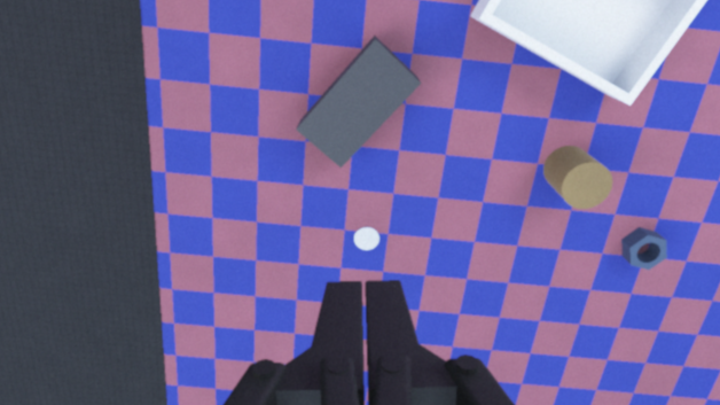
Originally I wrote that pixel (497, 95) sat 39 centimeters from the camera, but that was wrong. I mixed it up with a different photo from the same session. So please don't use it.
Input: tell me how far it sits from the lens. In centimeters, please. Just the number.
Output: 42.1
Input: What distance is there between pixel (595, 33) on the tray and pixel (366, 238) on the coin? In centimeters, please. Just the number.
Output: 25.4
